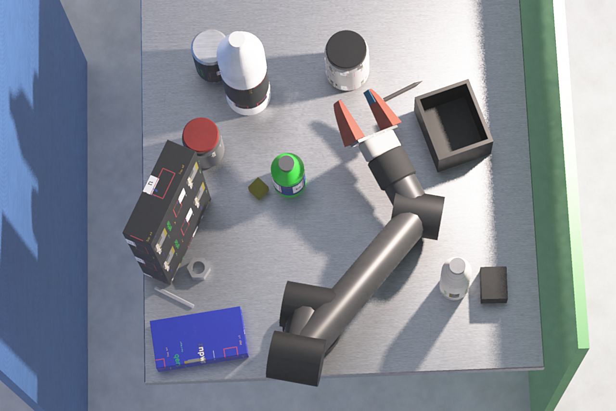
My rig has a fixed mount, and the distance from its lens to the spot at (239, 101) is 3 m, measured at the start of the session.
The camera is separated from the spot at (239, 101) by 3 m.
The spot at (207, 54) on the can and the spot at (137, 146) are 0.8 m apart.
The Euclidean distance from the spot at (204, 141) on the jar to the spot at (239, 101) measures 0.1 m.
